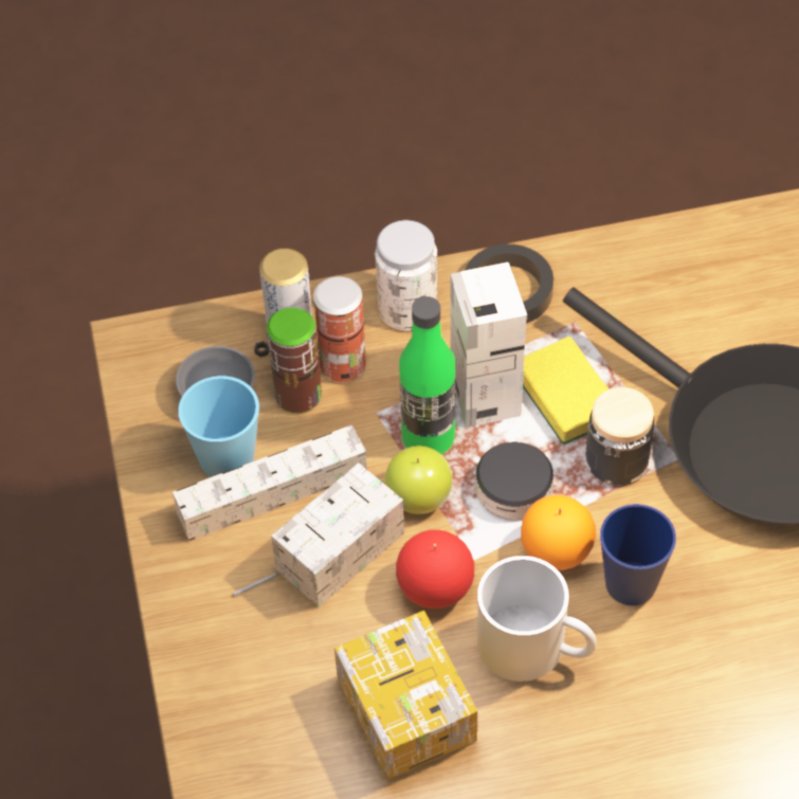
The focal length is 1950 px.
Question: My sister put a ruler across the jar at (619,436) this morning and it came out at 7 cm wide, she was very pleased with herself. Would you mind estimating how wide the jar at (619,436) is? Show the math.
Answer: Actual size ~ 7.0 cm (given)
No estimate is needed, so the answer is 7.0 cm.
